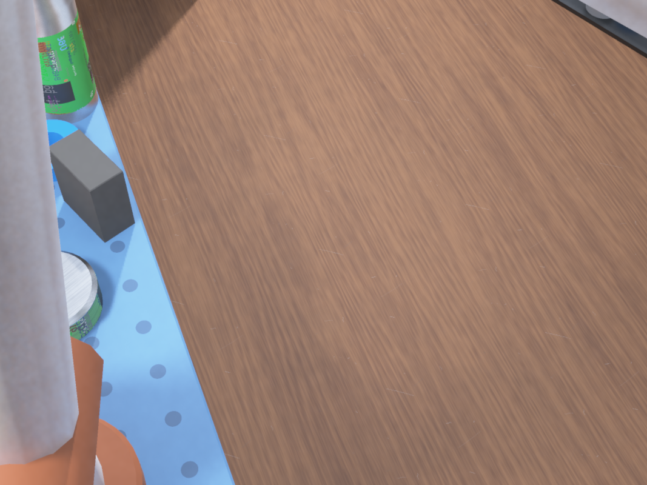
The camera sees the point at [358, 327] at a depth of 146.8 cm.
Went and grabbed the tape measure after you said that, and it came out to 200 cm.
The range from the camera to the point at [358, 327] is 200 cm.
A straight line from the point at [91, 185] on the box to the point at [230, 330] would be 99.5 cm long.
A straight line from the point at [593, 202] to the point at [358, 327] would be 71.9 cm long.
